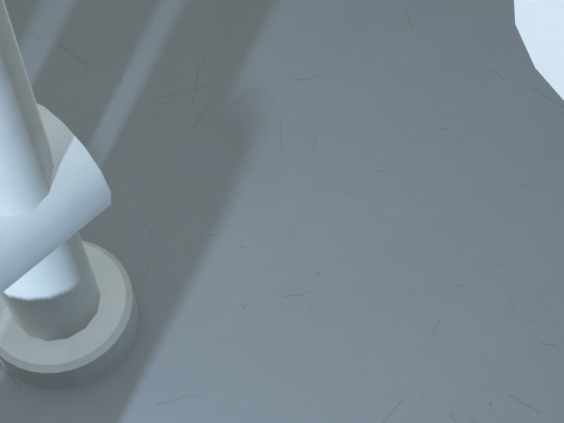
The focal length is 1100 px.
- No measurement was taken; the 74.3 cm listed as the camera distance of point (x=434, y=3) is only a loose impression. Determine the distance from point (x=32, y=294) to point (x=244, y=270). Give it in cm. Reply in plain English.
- Around 17.3 cm, point to point.
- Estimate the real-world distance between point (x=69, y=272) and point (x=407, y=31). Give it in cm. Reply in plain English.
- Close to 37.8 cm.
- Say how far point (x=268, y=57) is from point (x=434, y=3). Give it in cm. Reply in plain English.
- ~15 cm
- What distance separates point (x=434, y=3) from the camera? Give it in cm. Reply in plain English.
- Depth: 92 cm.
